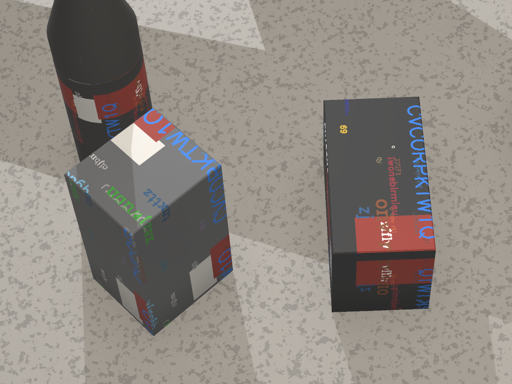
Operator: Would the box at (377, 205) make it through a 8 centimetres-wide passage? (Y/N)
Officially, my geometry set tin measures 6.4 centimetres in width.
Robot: Y
